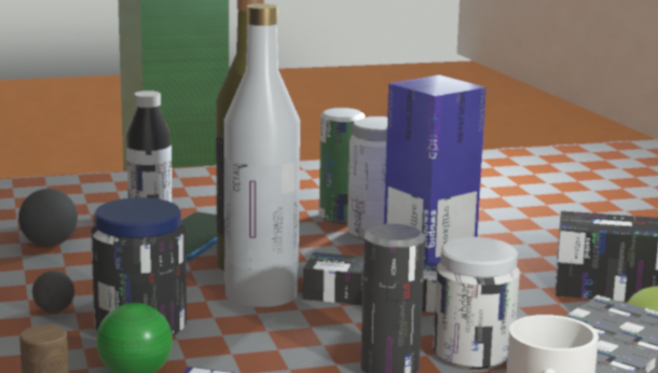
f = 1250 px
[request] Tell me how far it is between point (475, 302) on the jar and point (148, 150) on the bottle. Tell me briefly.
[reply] The distance from point (475, 302) on the jar to point (148, 150) on the bottle is 52 centimetres.
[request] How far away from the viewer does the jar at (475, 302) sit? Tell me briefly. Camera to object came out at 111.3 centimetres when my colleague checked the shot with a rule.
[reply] The z-distance from the camera to the jar at (475, 302) is 111.3 centimetres.
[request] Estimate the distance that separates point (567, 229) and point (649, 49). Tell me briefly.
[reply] Measured point to point, point (567, 229) and point (649, 49) are 358.8 centimetres apart.
